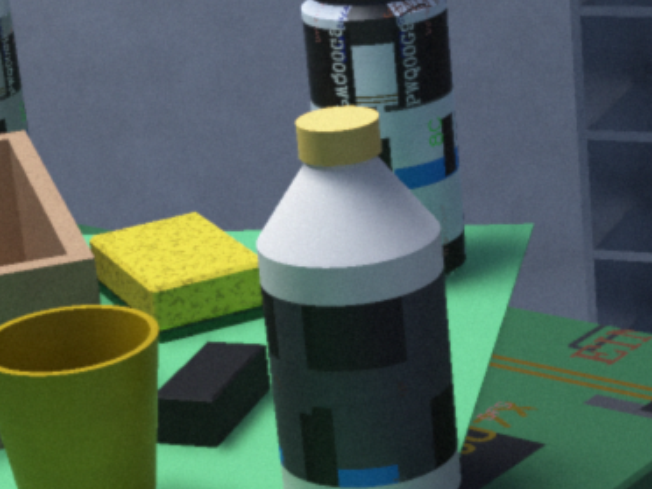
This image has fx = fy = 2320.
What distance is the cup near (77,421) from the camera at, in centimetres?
Estimated at 82.8 cm.
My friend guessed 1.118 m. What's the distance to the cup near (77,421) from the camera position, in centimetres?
Roughly 82.8 cm from the viewpoint.
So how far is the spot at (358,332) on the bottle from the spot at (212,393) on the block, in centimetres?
About 11.8 cm apart.
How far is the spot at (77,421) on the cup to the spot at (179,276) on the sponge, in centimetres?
Roughly 22.3 cm in a straight line.
